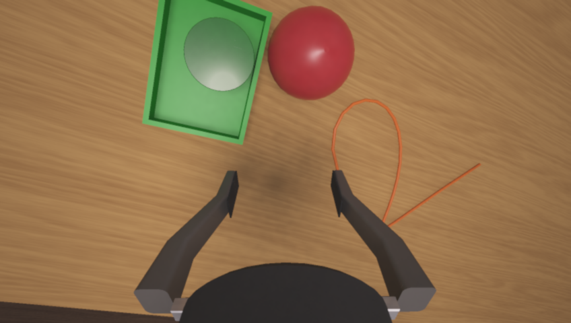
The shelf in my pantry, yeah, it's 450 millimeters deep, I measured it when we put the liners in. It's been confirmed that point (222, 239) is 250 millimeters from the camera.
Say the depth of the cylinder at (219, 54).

It's 172 millimeters away.

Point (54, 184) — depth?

202 millimeters from the camera.

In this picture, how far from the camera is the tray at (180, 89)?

201 millimeters from the camera.

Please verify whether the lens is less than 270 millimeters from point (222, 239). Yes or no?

yes

